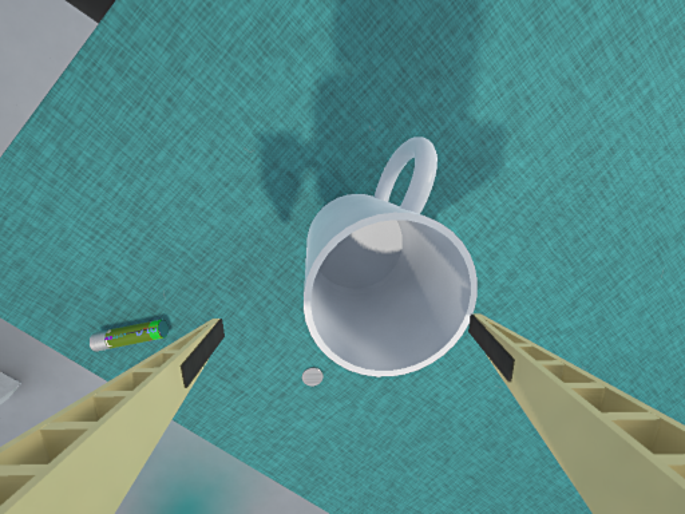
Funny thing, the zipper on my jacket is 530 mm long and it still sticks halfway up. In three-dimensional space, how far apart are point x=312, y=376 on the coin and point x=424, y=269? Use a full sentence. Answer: Going straight from point x=312, y=376 on the coin to point x=424, y=269 covers 143 mm.
